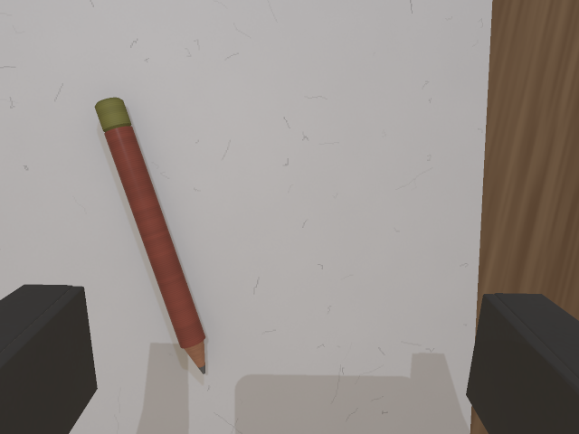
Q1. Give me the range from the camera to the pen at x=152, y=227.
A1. Maybe 0.15 m.

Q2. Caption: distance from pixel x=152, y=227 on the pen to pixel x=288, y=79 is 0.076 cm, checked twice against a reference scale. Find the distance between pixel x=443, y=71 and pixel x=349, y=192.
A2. They're about 0.063 m apart.

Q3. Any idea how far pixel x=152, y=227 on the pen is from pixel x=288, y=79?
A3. I think there's been a mix-up: it looks like 0.076 m, not 0.076 cm.

